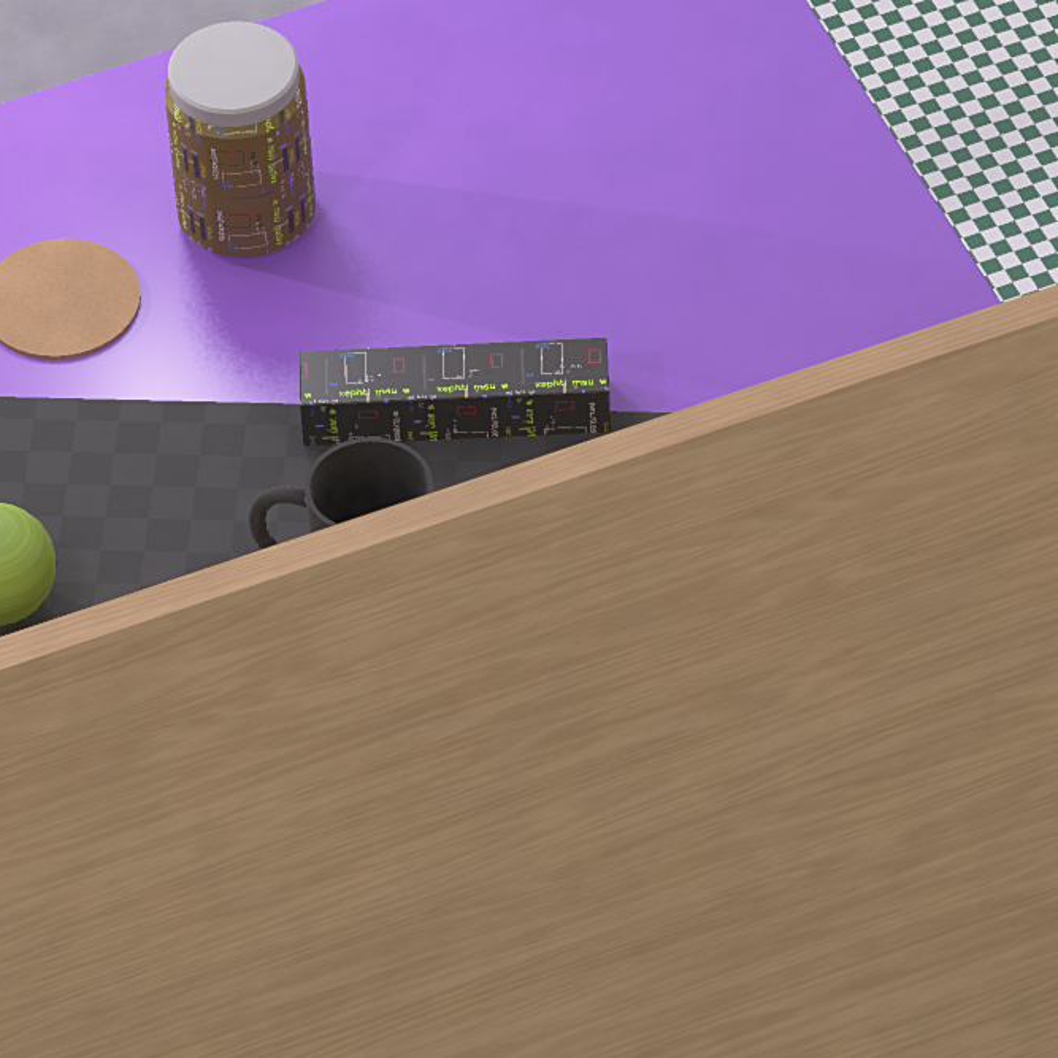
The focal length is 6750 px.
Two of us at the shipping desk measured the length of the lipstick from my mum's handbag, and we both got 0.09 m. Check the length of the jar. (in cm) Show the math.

Depth: about 413.6 cm
Opposite edges: (229, 22), (249, 256)
Size in pixels = sqrt((249 - 229)^2 + (256 - 22)^2) = 235 px
True size = depth * size in pixels / focal length = 413.6 * 235 / 6750 = 14.4 cm
